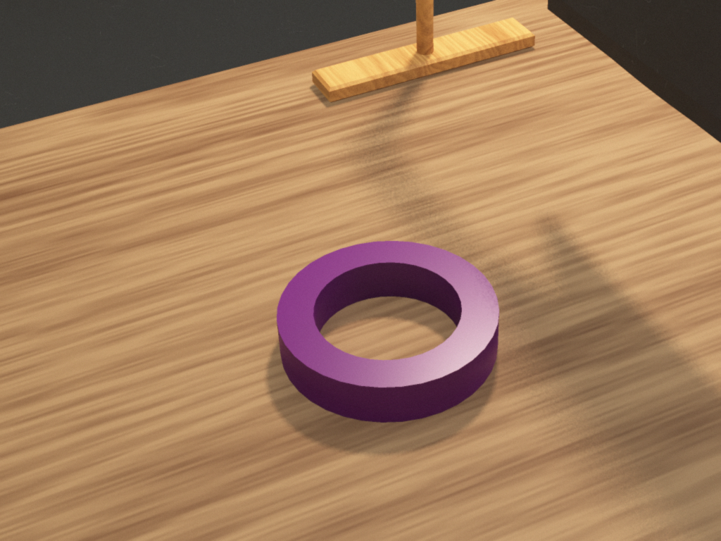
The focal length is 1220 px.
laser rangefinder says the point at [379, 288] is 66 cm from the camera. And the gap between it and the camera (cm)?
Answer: The camera is 66 cm from the point at [379, 288].
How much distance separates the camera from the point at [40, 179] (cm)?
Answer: It's 76.6 cm away.
